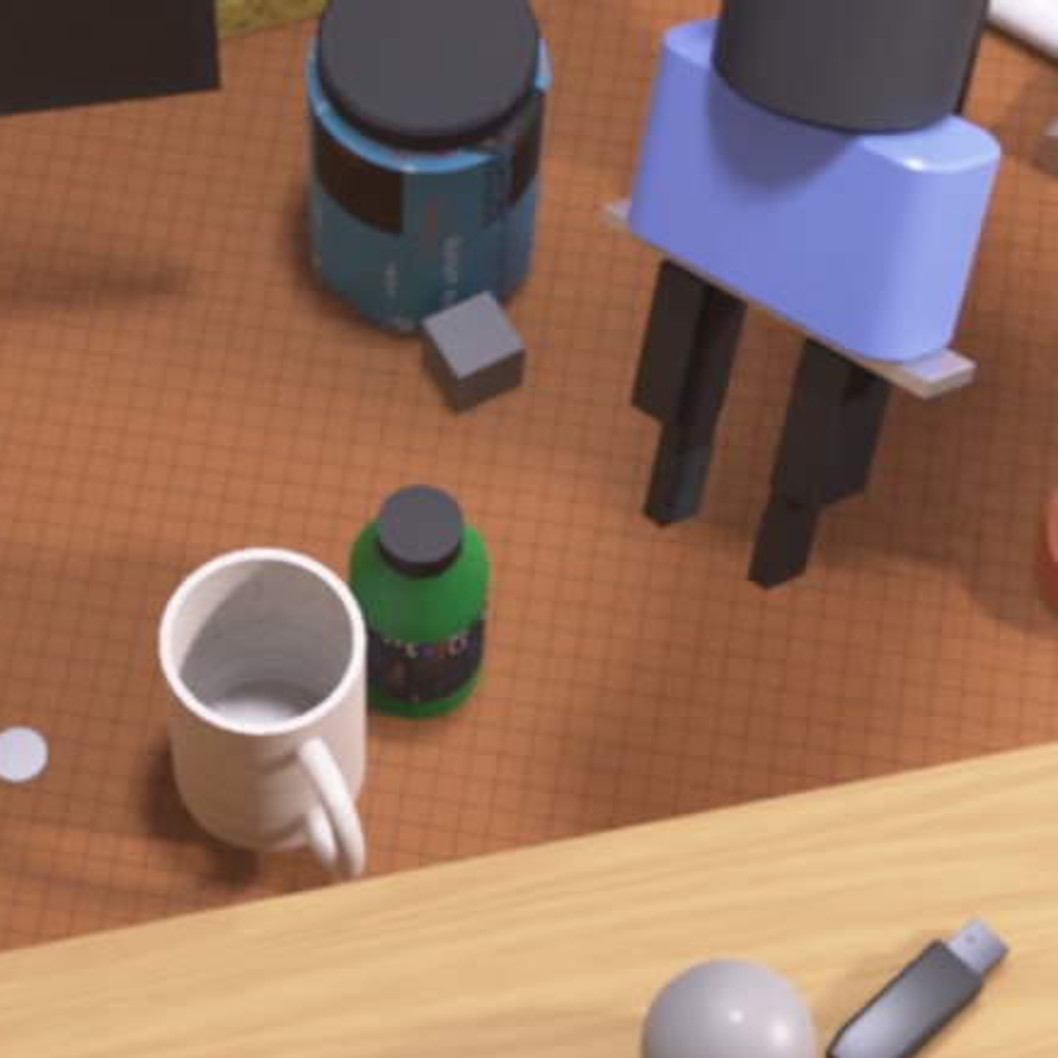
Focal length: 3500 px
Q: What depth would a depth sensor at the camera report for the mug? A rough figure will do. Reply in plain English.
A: Depth: 127 centimeters.
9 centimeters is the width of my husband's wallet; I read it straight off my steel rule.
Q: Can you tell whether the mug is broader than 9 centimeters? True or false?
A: false
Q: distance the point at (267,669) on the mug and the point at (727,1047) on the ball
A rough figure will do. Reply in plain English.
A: Approximately 46 centimeters.
